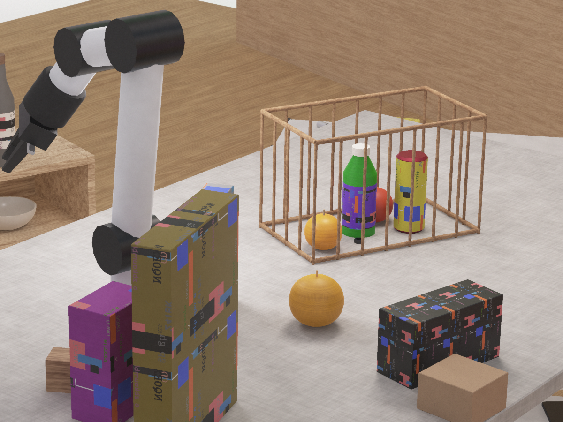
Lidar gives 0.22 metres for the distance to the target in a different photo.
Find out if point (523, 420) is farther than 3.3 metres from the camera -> Yep
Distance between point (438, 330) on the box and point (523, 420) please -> Approx. 1.95 metres
